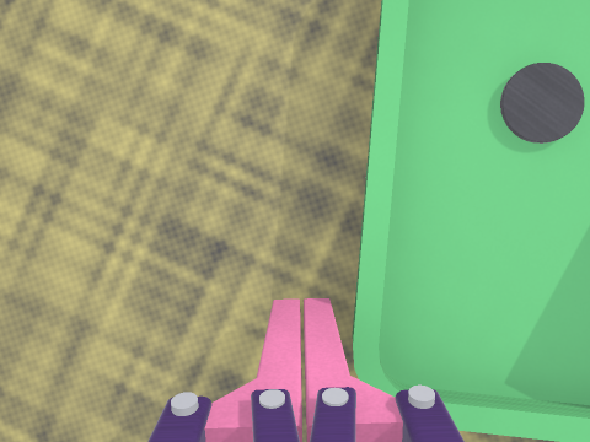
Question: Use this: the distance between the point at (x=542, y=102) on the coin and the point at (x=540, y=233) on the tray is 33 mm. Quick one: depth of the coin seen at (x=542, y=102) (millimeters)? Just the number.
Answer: 130

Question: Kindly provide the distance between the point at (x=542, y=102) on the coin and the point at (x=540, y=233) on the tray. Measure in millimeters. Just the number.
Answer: 33

